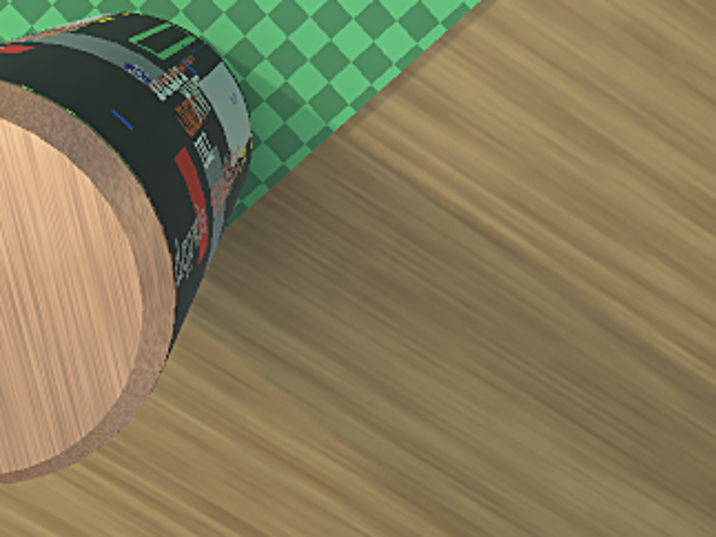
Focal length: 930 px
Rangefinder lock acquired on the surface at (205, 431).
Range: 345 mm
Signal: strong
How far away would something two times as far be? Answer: Going by the figure you gave, it's 690 mm.
